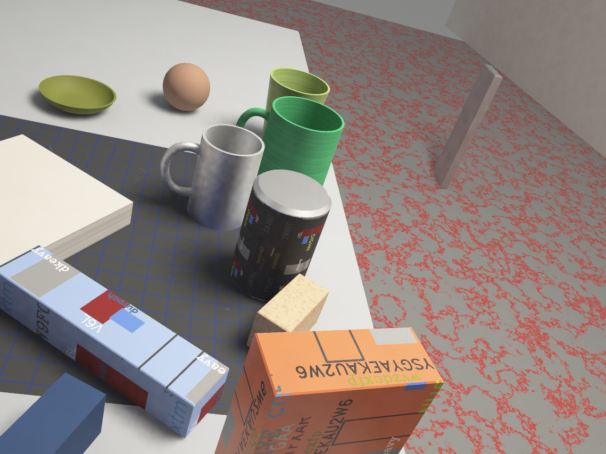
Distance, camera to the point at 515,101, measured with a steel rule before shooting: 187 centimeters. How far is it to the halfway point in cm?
93.5
